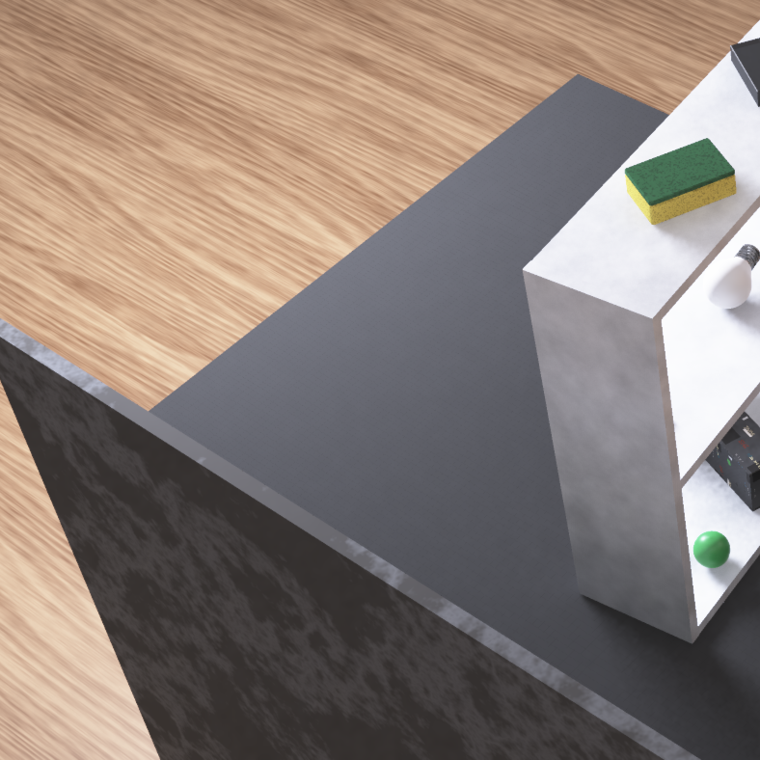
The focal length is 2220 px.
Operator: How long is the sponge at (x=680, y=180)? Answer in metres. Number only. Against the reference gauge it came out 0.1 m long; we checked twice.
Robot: 0.1
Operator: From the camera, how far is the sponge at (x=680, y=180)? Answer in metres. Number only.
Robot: 2.14
